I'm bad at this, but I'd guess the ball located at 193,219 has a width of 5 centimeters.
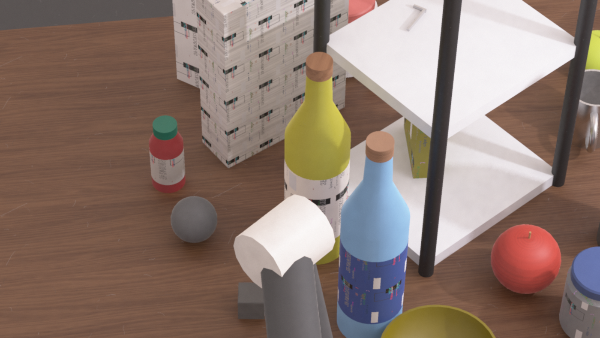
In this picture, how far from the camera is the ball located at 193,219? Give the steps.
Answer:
Real span: about 5.6 cm
Opposite edges: (170, 219), (217, 219)
Apparent span = 217 - 170 = 47 px
Focal length: about 1700 px
Depth = focal length * real span / apparent span = 1700 * 5.6 / 47 = 202.6 cm
